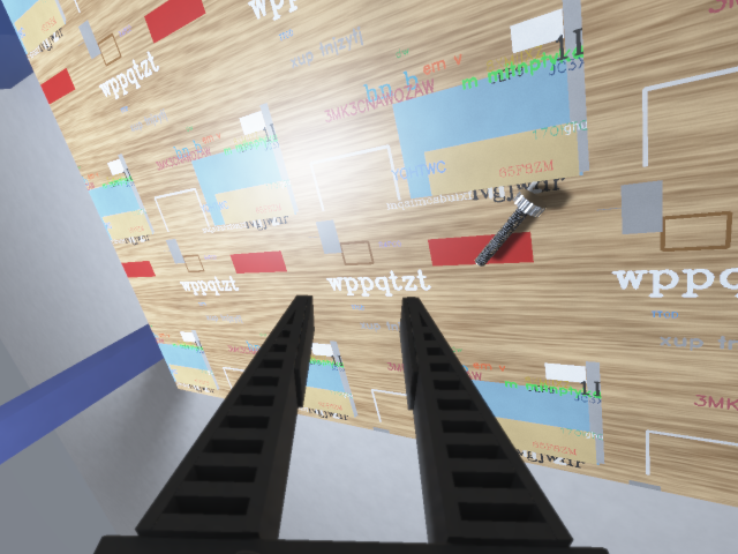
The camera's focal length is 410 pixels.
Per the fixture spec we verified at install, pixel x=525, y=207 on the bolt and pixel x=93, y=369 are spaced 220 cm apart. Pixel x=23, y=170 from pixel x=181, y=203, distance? 318.6 cm
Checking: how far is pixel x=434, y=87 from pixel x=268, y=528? 34.5 cm
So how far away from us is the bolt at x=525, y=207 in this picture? 33.5 cm
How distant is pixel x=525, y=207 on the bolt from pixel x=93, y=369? 220 cm
